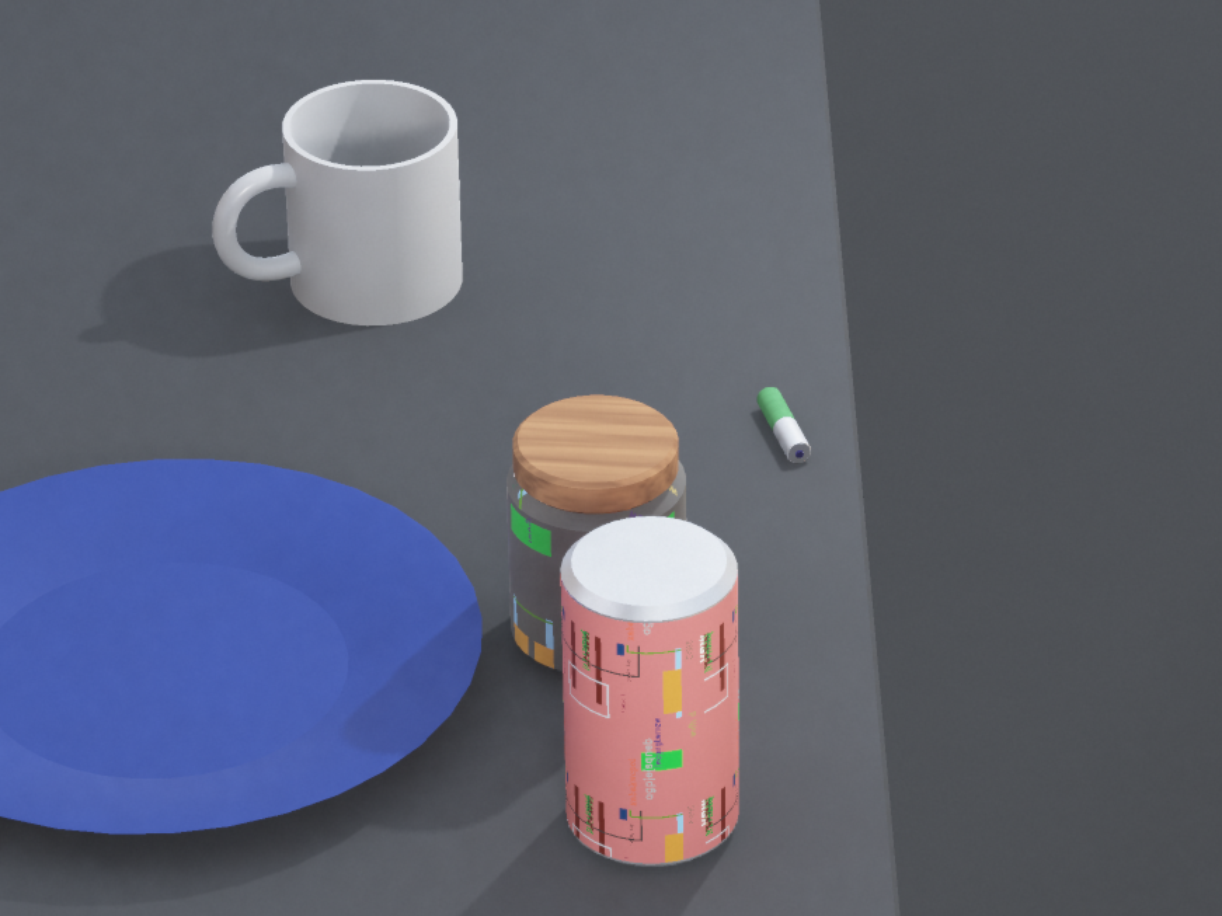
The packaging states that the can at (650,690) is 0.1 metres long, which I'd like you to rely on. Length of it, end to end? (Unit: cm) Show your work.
Real size = 10.0 cm (your figure)
There's nothing to calculate: the length is 10.0 cm.
